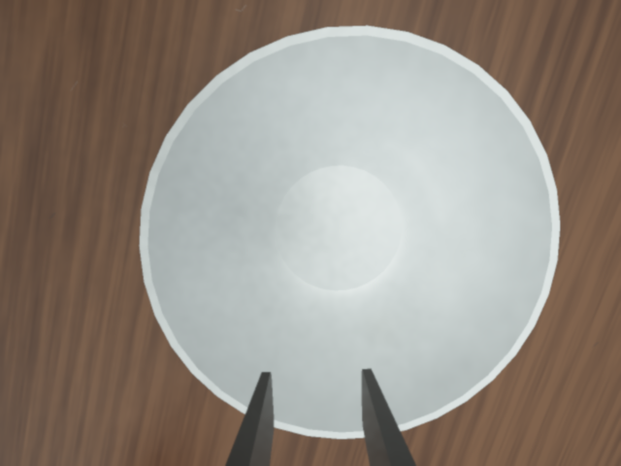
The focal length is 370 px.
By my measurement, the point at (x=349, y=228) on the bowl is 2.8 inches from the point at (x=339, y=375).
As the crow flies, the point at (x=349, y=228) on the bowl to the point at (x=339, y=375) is 2.8 inches.
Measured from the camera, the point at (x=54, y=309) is 7.8 inches away.
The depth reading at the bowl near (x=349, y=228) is 7.5 inches.
